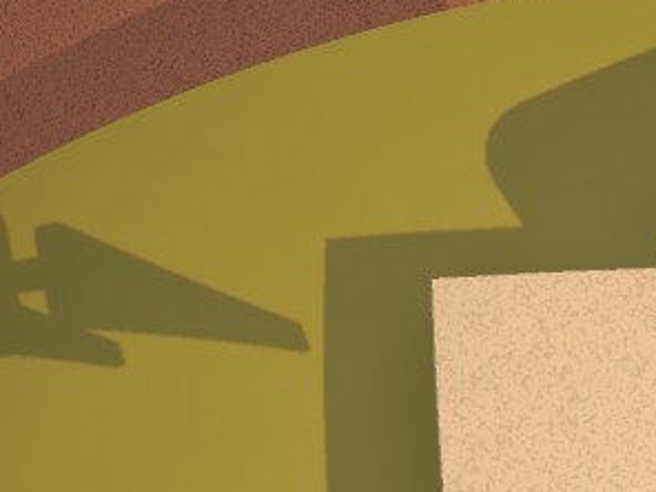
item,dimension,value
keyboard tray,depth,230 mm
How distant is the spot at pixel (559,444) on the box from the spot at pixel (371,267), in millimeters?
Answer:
approximately 125 mm
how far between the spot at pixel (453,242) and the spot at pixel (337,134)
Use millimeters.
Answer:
approximately 87 mm
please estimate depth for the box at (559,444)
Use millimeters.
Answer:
approximately 213 mm
